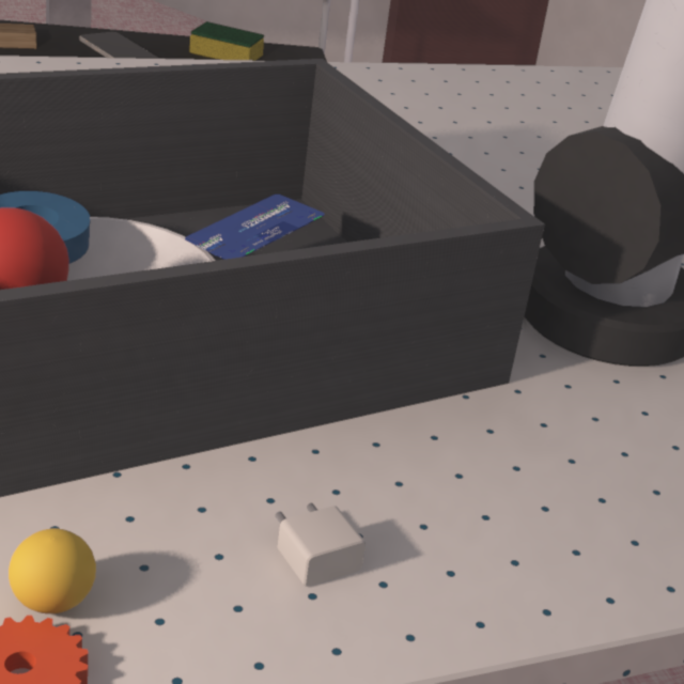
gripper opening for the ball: 39 mm.
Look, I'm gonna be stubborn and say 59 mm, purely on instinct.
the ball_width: 39 mm.
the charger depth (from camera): 614 mm.
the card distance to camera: 843 mm.
